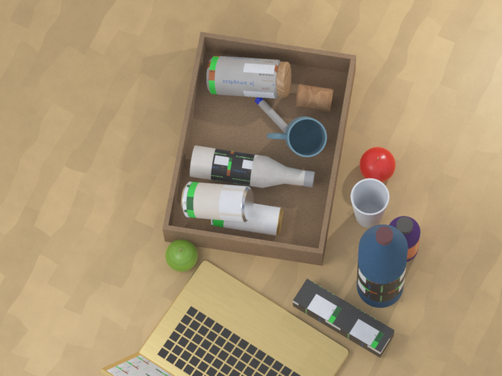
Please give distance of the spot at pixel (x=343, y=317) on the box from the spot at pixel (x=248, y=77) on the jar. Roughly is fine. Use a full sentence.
The 3D distance between the spot at pixel (x=343, y=317) on the box and the spot at pixel (x=248, y=77) on the jar comes to 0.5 m.
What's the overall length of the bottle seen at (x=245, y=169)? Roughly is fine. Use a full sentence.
The true length of the bottle seen at (x=245, y=169), not its pixel size, is 0.2 m.
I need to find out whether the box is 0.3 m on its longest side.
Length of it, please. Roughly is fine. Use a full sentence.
The overall length of the box works out to 0.2 m.
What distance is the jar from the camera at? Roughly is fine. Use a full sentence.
The jar is at a depth of 4.6 m.
